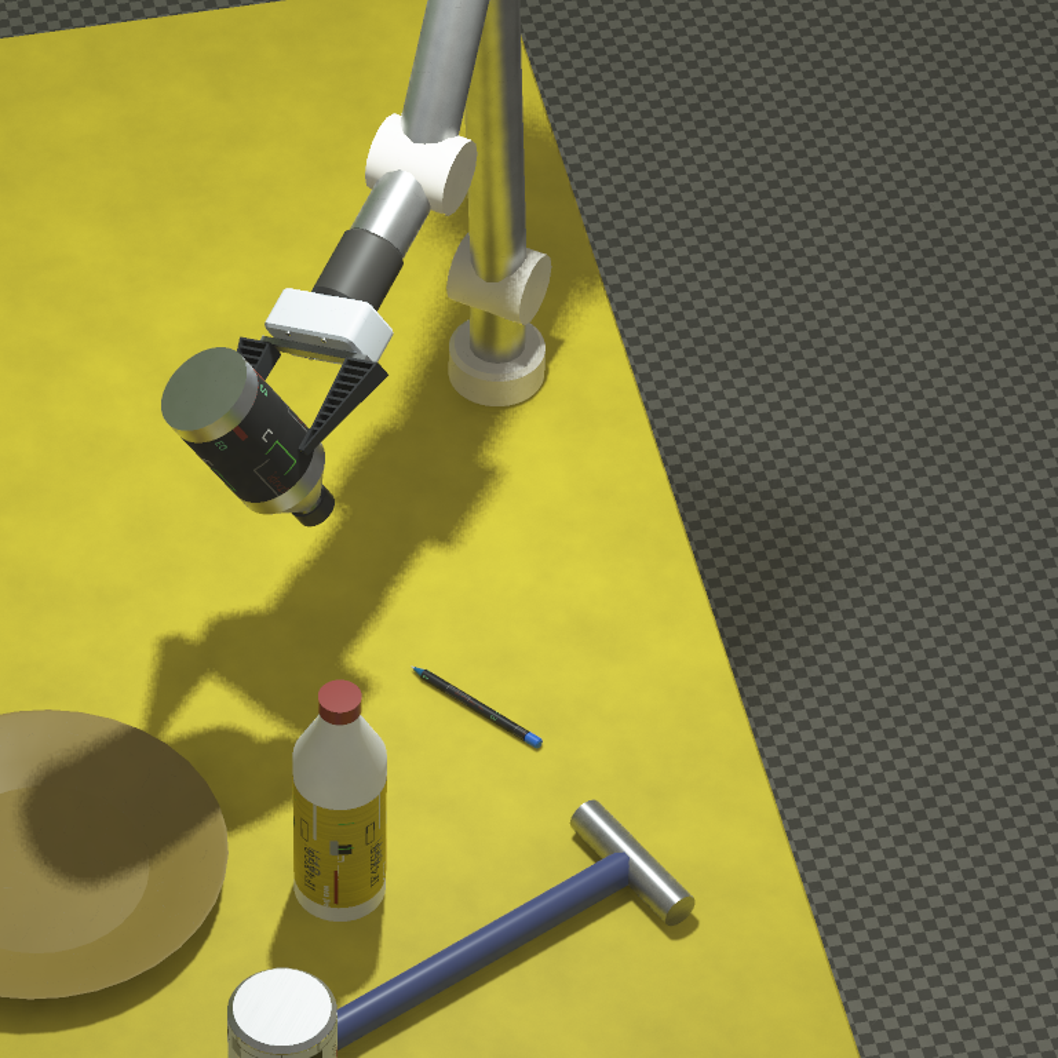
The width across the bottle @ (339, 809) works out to 0.06 m.
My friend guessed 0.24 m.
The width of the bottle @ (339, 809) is 0.06 m.
